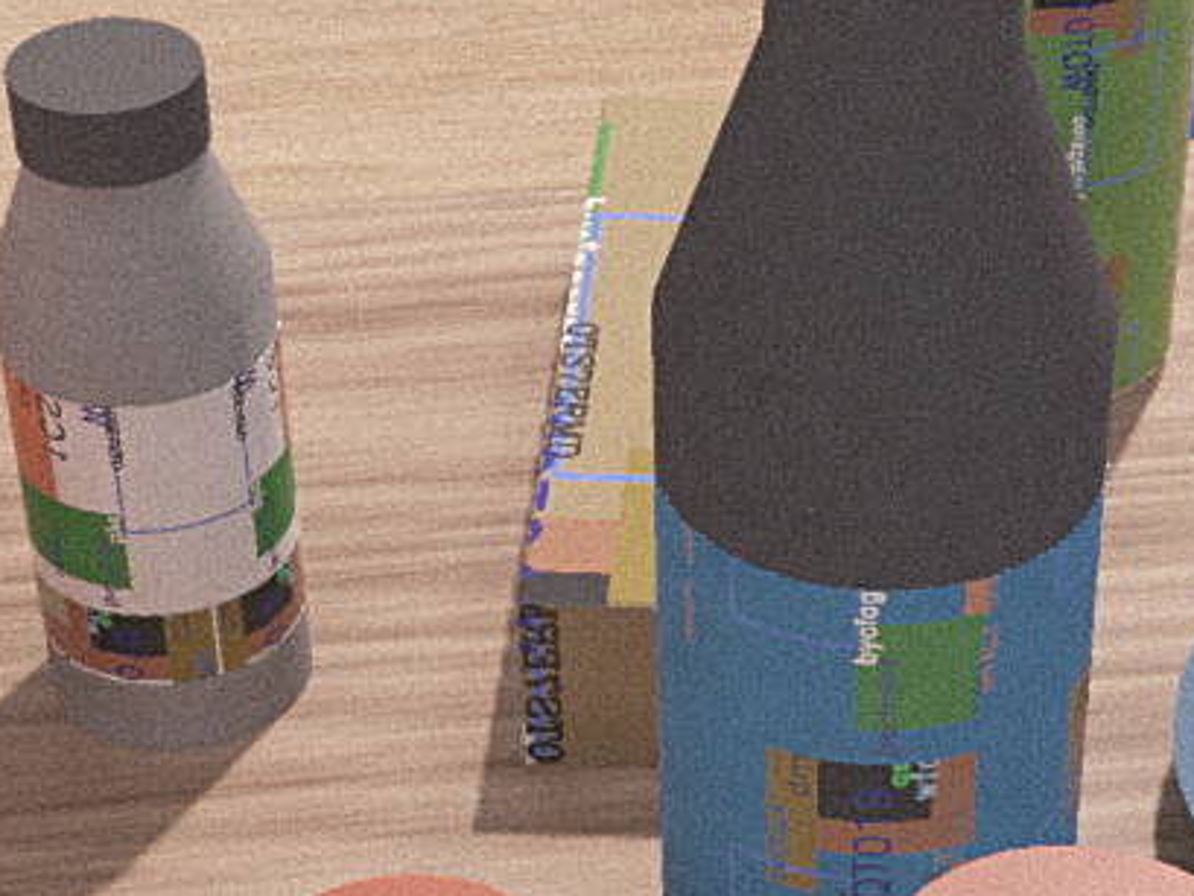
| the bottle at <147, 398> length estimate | 0.124 m |
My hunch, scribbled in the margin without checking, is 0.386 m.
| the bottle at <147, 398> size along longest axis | 0.124 m |
